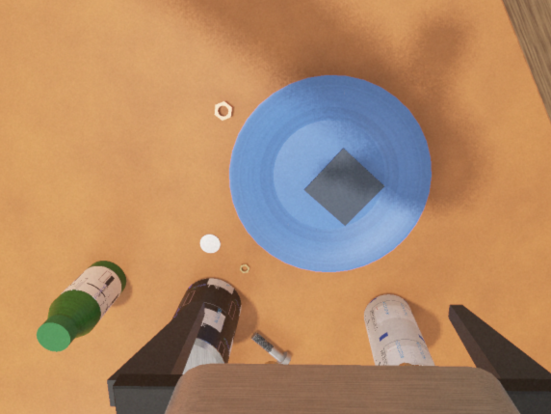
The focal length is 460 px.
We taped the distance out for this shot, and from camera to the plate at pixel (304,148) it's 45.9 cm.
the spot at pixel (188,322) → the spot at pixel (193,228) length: 34.6 cm.
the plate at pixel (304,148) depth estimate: 45.9 cm.
